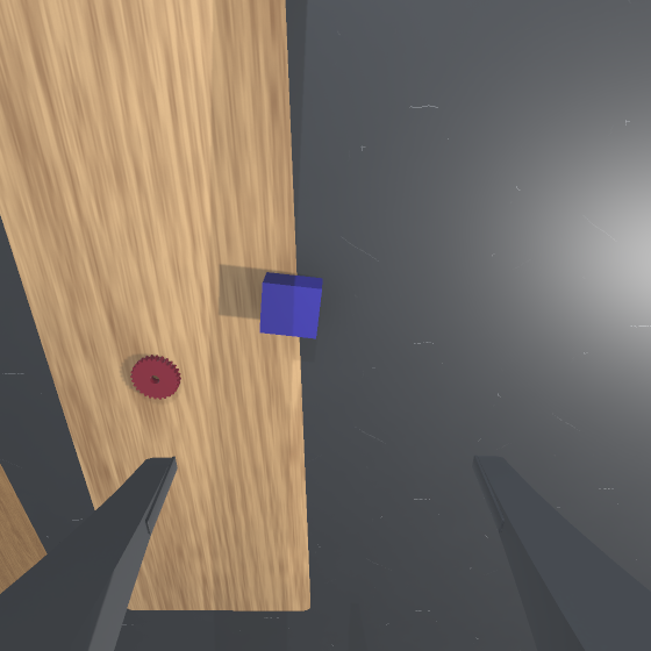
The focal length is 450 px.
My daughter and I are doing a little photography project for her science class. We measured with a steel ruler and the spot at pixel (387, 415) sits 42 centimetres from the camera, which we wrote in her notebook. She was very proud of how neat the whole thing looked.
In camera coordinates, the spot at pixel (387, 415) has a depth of 42 centimetres.
